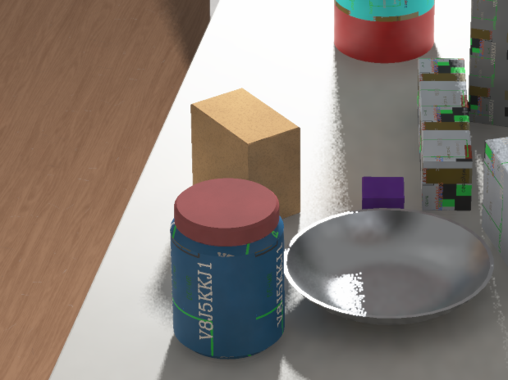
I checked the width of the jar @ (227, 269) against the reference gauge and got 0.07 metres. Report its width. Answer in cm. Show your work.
Real size = 7.0 cm (as stated)
So the width is 7.0 cm.
